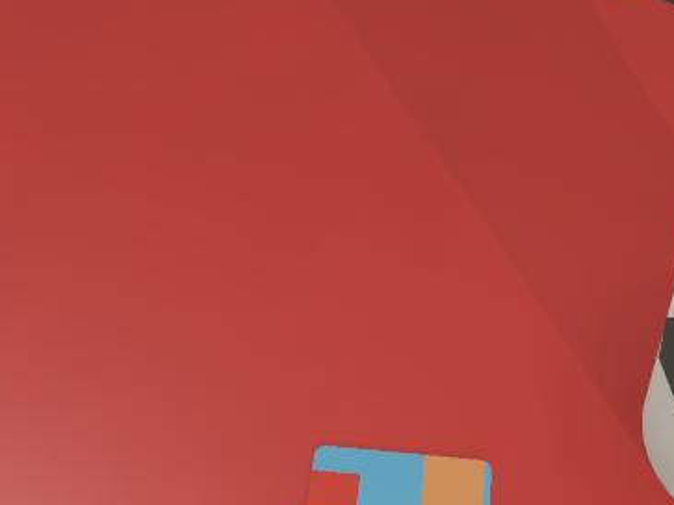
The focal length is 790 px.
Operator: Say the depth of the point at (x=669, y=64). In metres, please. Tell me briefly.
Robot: That's 0.302 m.
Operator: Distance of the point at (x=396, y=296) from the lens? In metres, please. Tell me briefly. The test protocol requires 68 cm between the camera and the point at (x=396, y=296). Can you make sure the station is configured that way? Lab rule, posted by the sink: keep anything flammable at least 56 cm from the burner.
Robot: The point at (x=396, y=296) sits about 0.266 m away.
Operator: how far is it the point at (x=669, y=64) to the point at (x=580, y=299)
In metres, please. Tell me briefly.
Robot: I'd say 0.111 m.
